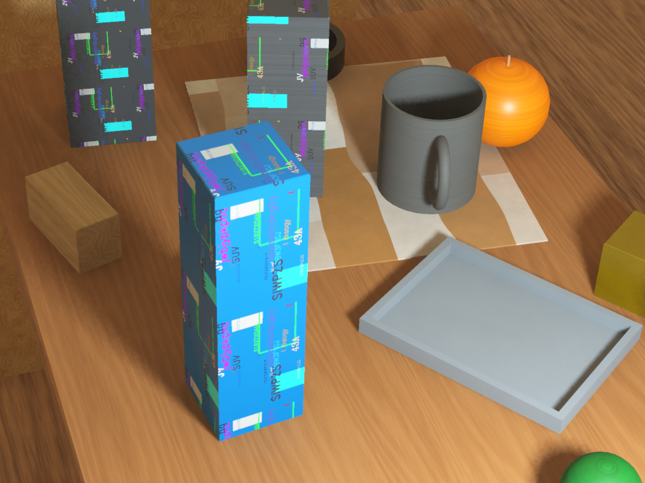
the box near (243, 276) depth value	93.8 centimetres
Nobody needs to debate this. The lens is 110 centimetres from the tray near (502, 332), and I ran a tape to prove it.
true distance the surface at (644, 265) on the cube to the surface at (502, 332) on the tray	11.9 centimetres
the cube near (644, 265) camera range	109.8 centimetres
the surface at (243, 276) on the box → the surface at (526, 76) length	43.3 centimetres
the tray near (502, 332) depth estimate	110 centimetres
